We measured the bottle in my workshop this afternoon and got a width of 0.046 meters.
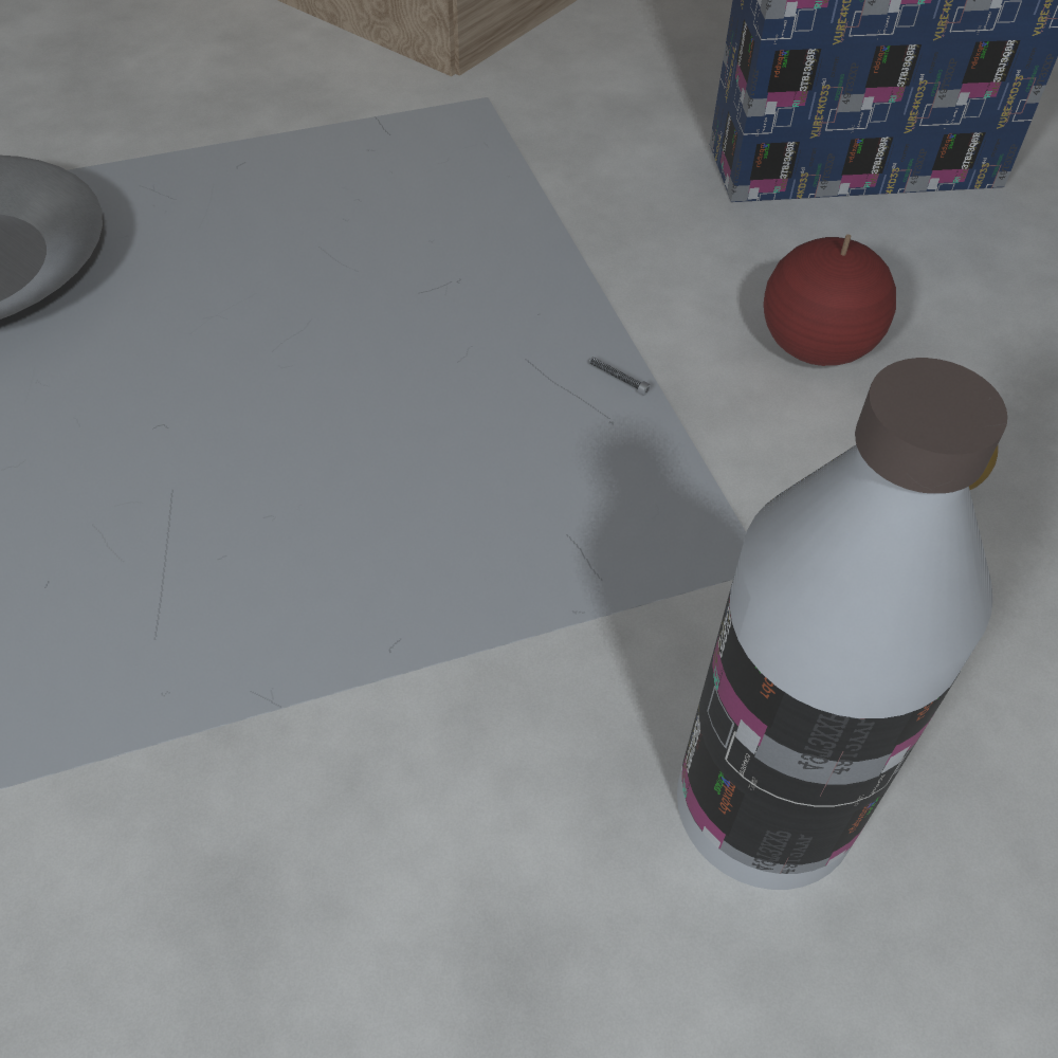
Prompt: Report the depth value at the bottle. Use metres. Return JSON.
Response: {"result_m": 0.198}

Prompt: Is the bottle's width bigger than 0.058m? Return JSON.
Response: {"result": false}

